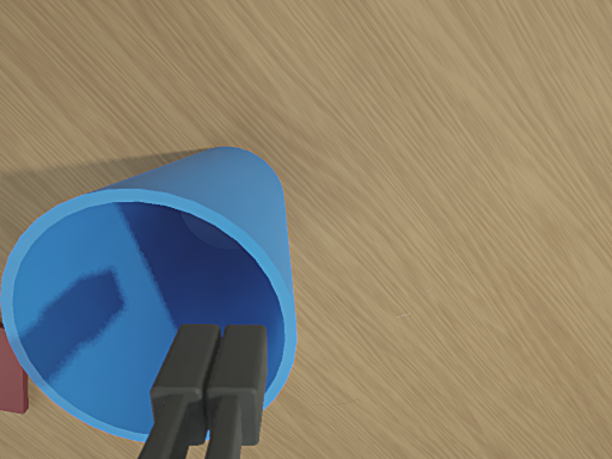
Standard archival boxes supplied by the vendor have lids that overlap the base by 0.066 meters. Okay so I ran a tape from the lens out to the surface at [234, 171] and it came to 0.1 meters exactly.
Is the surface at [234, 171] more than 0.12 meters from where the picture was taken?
No
